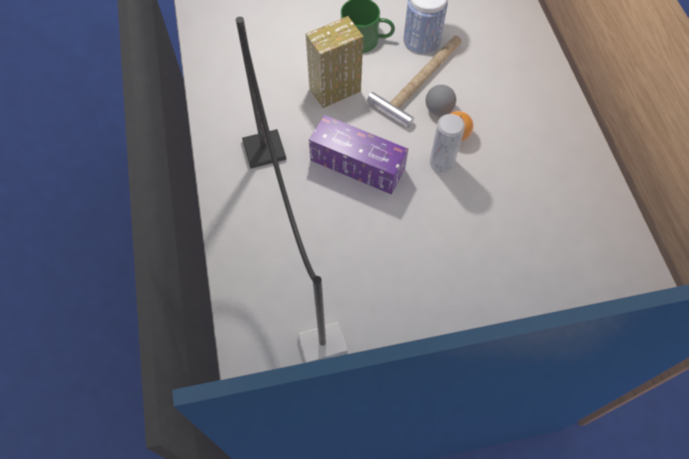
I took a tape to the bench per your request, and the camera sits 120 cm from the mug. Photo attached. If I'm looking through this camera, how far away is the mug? 120 cm
